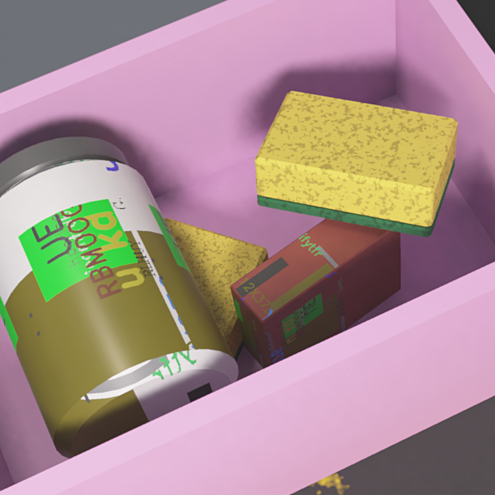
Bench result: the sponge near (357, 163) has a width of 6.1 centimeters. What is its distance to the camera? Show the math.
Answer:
Physical size = 6.1 cm (as stated)
Opposite edges: (343, 221), (365, 103)
Size in pixels = sqrt((365 - 343)**2 + (221 - 103)**2) = 120 px
Focal length ~ 1320 px
Distance = focal length * physical size / size in pixels = 1320 * 6.1 / 120 = 67.1 cm
